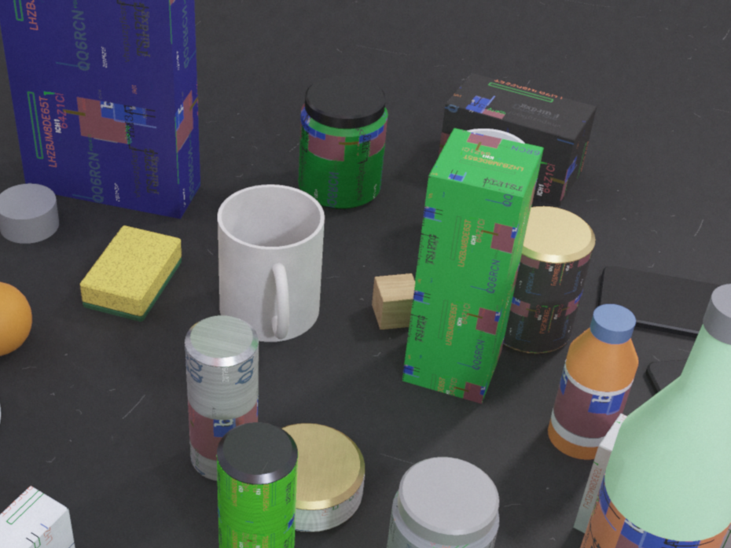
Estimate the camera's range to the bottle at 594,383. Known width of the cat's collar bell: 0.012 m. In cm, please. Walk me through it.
True span ≈ 5.0 cm
Edge pixels: (562, 370), (628, 391)
Apparent span = √((628 - 562)² + (391 - 370)²) = 69 px
Focal length ≈ 1140 px
Depth = focal length · true span / apparent span = 1140 · 5.0 / 69 = 82.6 cm
